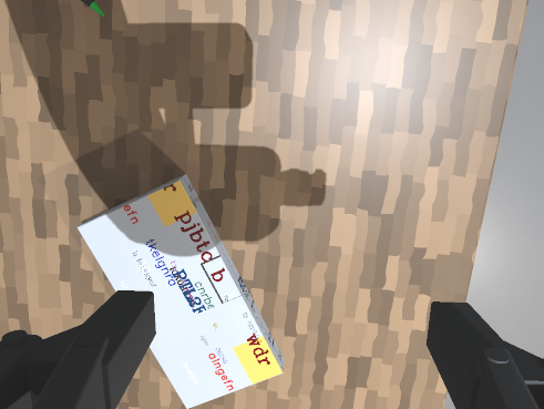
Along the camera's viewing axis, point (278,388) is 414mm out.
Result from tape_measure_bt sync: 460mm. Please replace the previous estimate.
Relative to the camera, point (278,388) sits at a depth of 460mm.
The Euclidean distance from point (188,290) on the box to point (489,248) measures 1254mm.
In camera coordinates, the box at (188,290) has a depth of 411mm.
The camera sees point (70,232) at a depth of 430mm.
